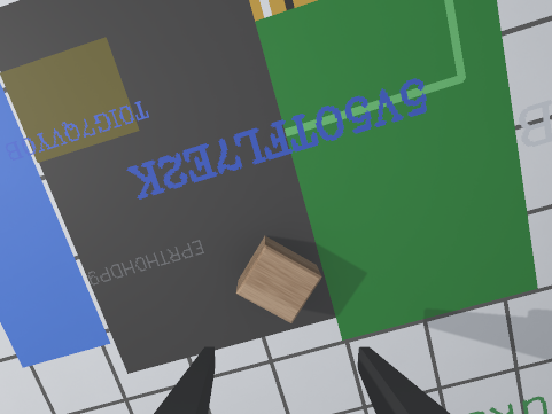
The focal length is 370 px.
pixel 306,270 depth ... 155 millimetres
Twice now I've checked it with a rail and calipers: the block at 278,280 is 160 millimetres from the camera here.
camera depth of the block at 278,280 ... 160 millimetres
